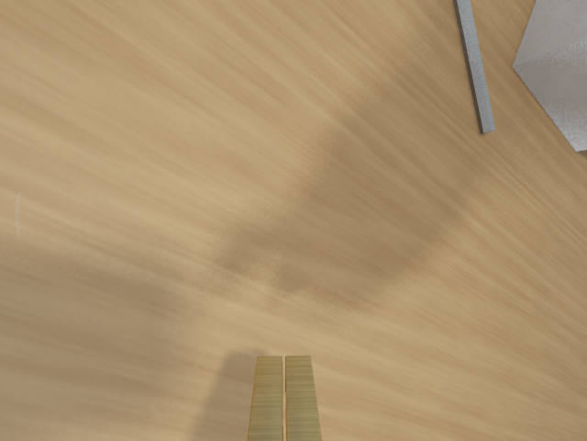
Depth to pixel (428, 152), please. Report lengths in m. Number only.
0.2
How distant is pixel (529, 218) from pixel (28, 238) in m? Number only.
0.27
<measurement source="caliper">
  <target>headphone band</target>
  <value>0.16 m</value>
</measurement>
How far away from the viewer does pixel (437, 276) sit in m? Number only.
0.2
